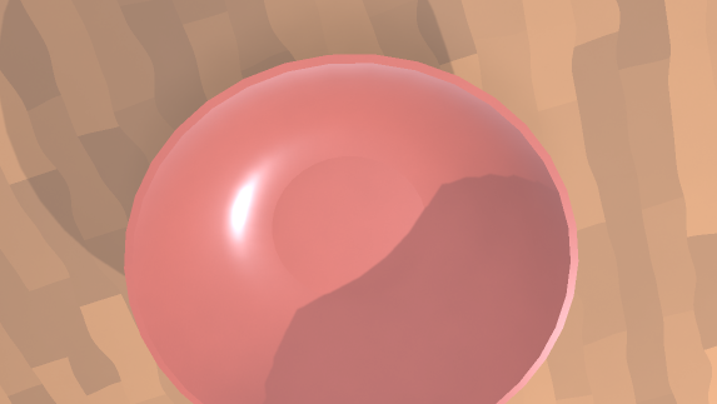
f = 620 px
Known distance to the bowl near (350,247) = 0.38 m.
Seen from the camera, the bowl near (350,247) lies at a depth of 0.38 m.
